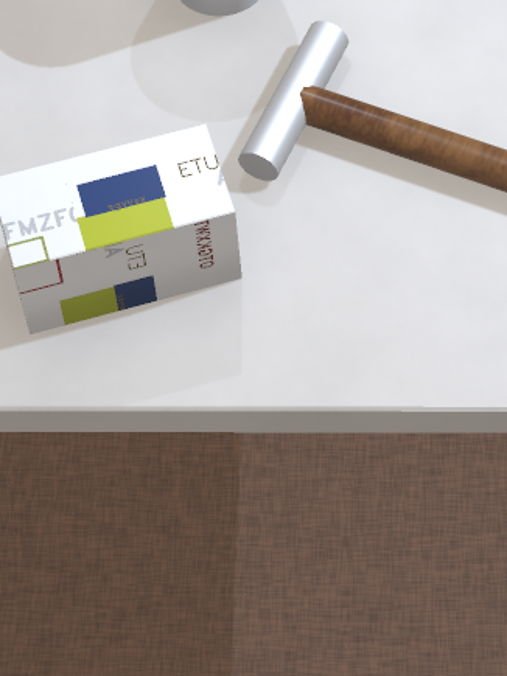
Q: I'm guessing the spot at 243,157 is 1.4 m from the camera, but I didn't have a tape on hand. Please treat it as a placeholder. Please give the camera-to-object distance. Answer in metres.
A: The depth is 1.41 m.
